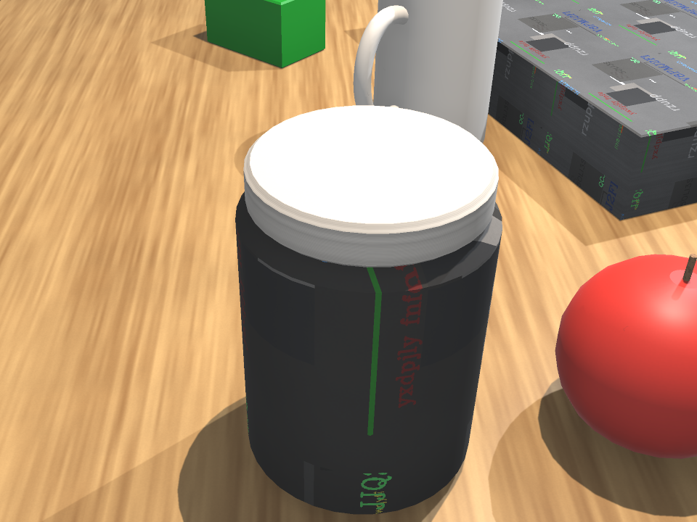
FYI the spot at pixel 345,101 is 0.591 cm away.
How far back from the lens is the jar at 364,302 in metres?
0.247 meters
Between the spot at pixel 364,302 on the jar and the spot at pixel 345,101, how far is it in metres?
0.365 meters
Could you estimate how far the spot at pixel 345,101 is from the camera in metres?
That 0.591 cm doesn't fit this picture. I'd estimate 0.591 meters.
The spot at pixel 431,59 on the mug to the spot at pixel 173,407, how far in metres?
0.254 meters
